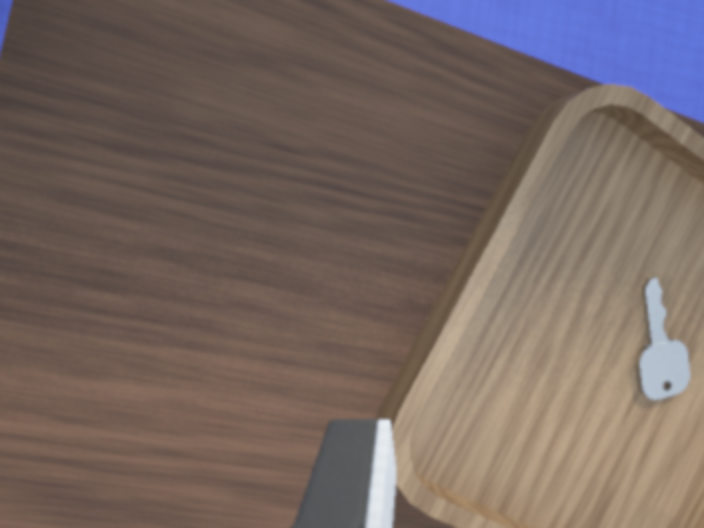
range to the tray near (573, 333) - 23.4 cm
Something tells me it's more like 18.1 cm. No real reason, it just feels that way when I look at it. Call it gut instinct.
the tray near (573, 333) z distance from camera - 23.4 cm
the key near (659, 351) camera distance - 23.6 cm
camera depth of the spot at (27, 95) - 20.4 cm
